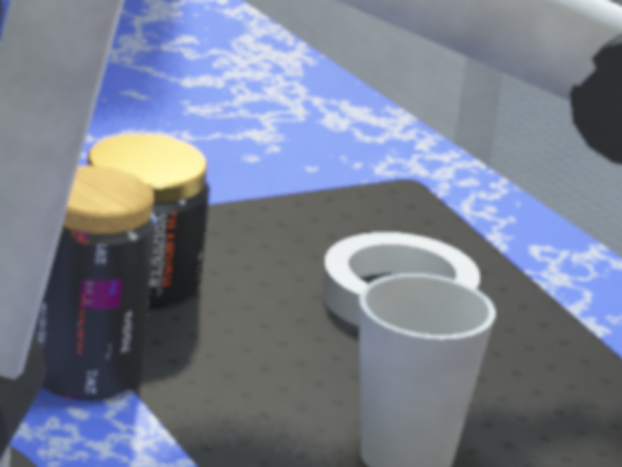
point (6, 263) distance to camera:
1.61 meters
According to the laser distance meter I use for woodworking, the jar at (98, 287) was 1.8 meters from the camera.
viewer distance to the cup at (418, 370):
1.75 meters
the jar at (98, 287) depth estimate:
1.8 meters
